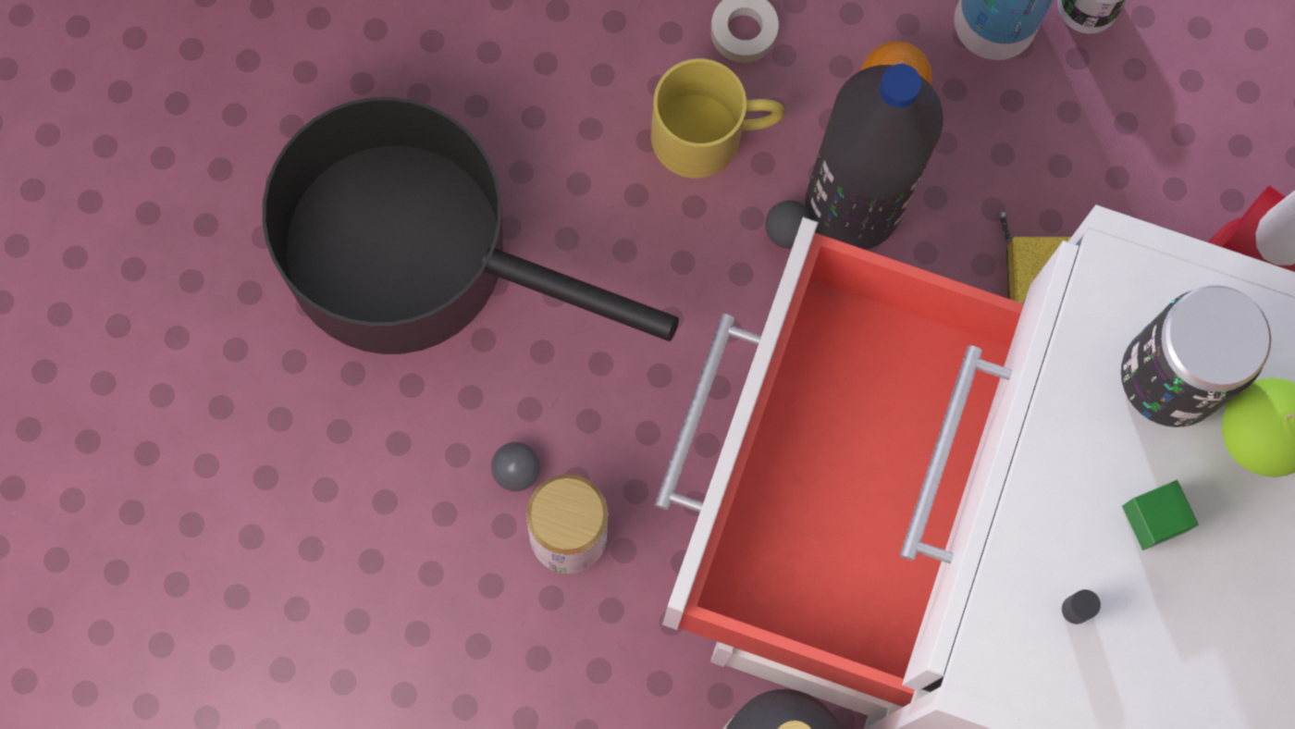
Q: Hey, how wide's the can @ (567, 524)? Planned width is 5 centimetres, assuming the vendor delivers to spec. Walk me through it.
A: Distance from the camera: about 179.2 cm
Endpoints: (527, 524), (607, 524)
Size in pixels = 607 - 527 = 80 px
Focal length: about 2220 px
True size = distance from the camera * size in pixels / focal length = 179.2 * 80 / 2220 = 6.5 cm
